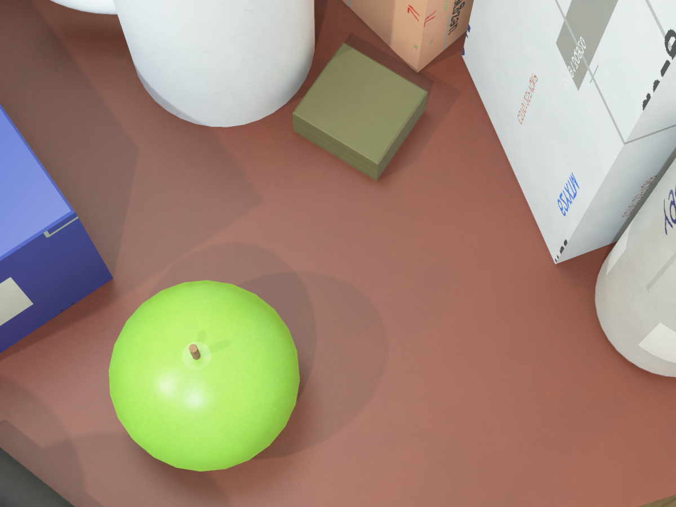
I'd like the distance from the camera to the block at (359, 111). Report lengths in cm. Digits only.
45
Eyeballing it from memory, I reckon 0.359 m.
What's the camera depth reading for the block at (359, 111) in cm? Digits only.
45
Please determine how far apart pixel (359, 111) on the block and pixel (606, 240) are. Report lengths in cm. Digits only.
9.6
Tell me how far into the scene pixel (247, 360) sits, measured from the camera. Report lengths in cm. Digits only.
38.9
